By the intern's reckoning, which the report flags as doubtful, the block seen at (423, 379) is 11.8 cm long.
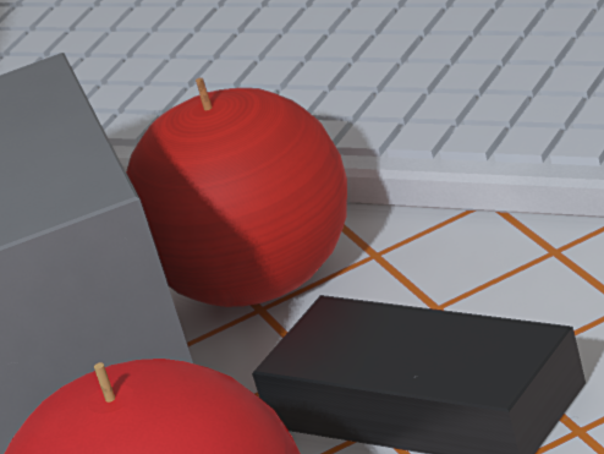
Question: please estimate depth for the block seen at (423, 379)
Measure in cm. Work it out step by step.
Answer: Real size ≈ 8.8 cm
Edge pixels: (262, 362), (573, 401)
Apparent size = √((573 − 262)² + (401 − 362)²) = 313 px
Focal length ≈ 2450 px
Distance = focal length × real size ÷ apparent size = 2450 × 8.8 ÷ 313 = 68.9 cm
